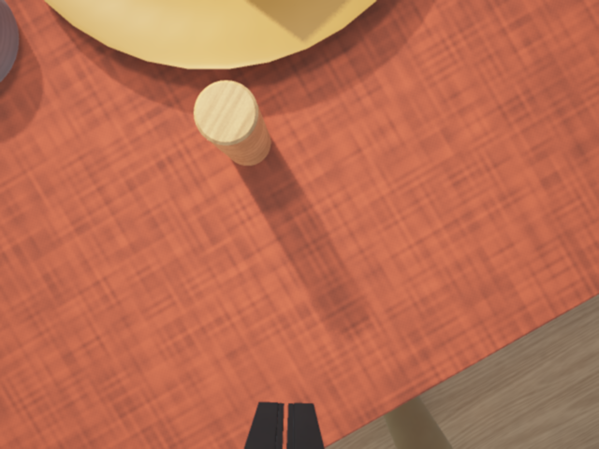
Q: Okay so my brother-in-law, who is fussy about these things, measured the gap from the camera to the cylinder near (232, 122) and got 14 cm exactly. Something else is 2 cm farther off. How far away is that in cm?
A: 16
